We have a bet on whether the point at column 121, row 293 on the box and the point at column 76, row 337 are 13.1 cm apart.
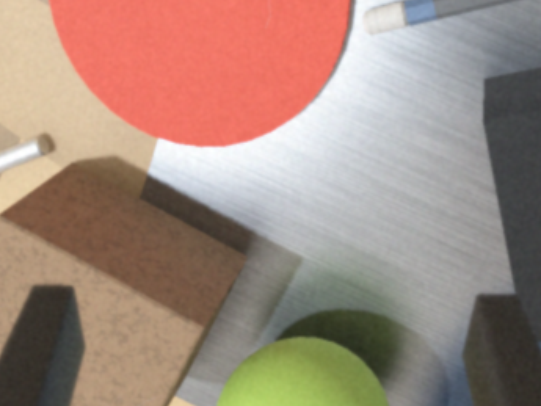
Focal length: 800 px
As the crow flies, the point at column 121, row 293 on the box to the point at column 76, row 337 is 13.3 cm.
